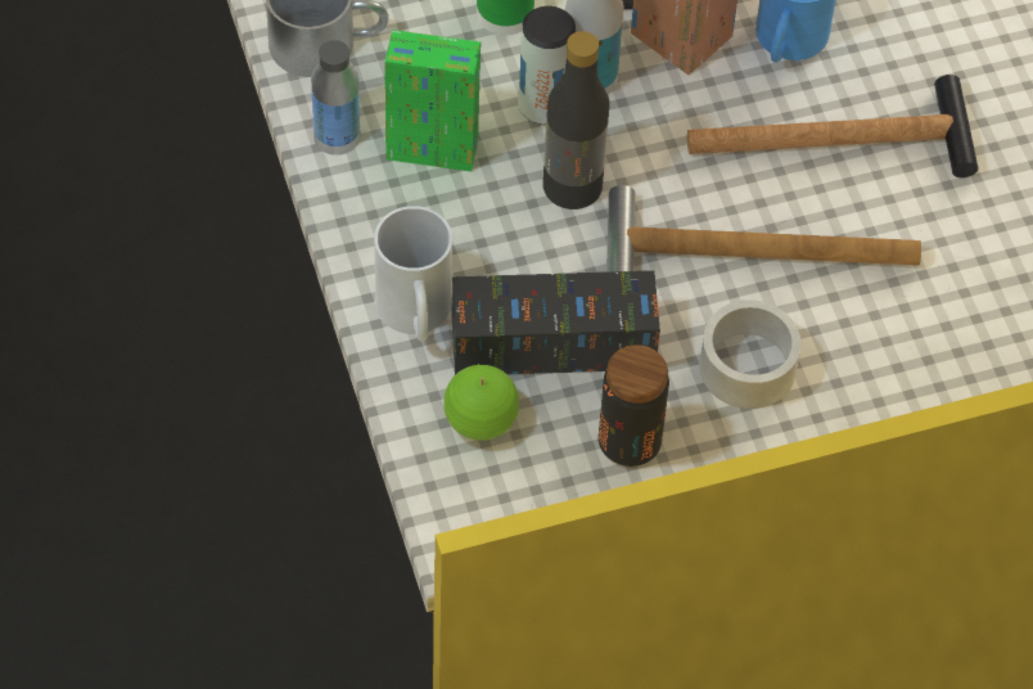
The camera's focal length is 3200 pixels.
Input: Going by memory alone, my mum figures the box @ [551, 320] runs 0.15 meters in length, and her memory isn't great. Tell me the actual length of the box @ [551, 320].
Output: Somewhere around 0.19 meters.
